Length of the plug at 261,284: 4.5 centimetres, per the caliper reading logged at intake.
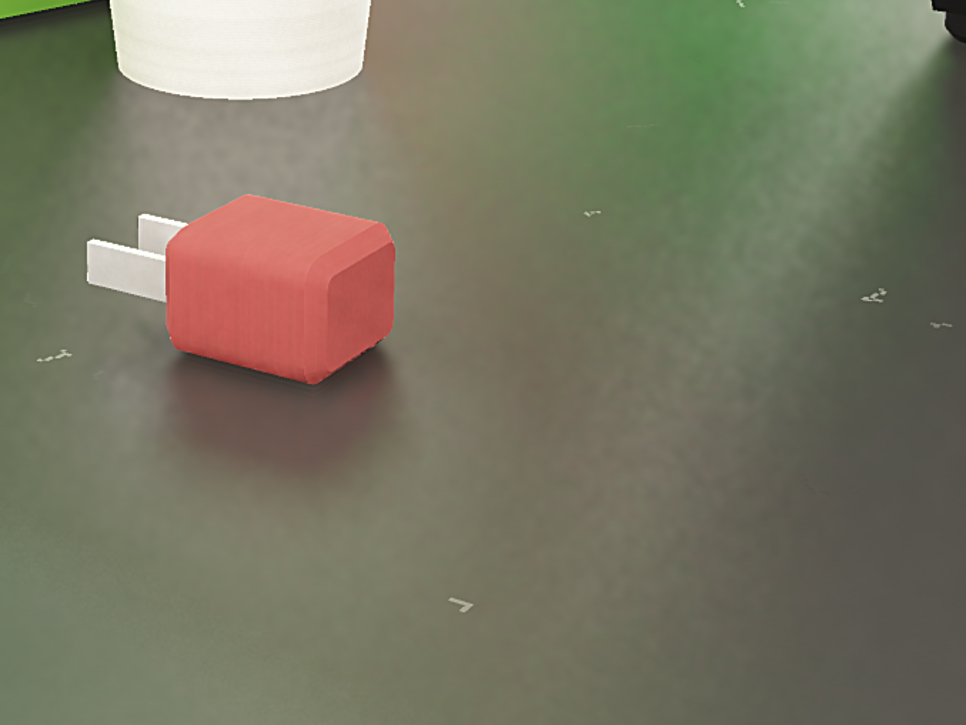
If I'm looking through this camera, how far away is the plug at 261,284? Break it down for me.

Real size = 4.5 cm (as stated)
Edge pixels: (88, 247), (393, 313)
Apparent size = sqrt((393 - 88)^2 + (313 - 247)^2) = 312 px
Focal length: about 2410 px
Depth = focal length * real size / apparent size = 2410 * 4.5 / 312 = 34.8 cm
